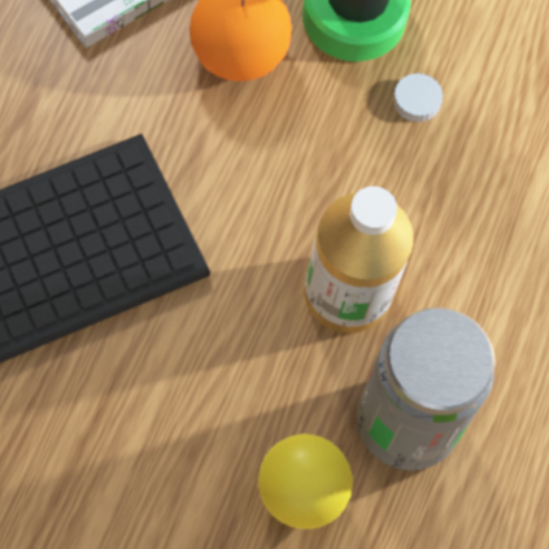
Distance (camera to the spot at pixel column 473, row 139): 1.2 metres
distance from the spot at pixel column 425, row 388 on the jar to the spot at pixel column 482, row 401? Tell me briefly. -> 0.043 metres
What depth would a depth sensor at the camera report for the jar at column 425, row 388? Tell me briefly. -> The camera is 0.97 metres from the jar at column 425, row 388.
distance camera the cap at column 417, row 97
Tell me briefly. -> That's 1.198 metres.
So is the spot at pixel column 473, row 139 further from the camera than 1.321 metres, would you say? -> No.
